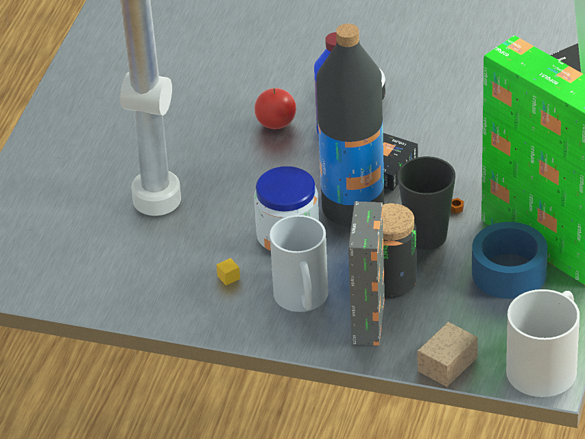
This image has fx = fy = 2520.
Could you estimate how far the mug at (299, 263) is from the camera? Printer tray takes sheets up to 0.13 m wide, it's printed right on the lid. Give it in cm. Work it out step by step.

Real size ≈ 7.3 cm
Opposite edges: (272, 264), (326, 262)
Apparent size = √((326 - 272)² + (264 - 262)²) = 54 px
Distance from the camera = focal length · real size / apparent size = 2520 · 7.3 / 54 = 340.7 cm
